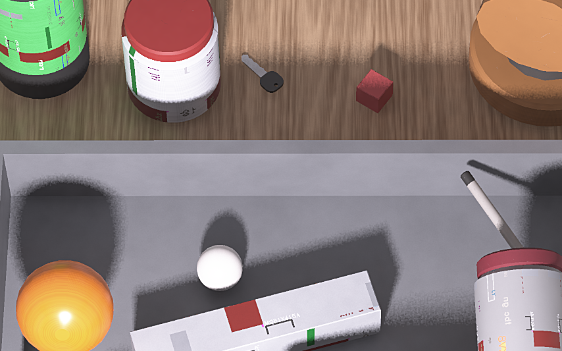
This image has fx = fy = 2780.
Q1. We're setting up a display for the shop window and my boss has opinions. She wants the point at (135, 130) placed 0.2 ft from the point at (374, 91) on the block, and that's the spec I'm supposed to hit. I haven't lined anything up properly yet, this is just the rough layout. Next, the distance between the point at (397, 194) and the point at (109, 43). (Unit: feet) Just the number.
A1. 1

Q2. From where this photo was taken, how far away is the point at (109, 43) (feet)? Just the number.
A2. 8.4

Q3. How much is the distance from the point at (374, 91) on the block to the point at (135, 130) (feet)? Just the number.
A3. 0.7

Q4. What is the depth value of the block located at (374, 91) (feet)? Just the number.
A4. 8.2

